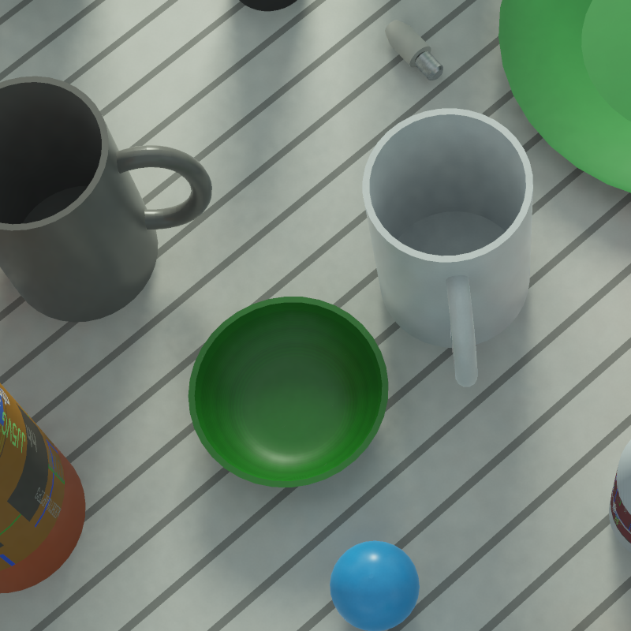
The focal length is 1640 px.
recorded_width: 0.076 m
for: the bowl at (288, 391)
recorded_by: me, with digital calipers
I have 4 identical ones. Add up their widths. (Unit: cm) 30.4 centimeters
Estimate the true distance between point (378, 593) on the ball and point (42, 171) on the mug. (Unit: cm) 22.2 centimeters
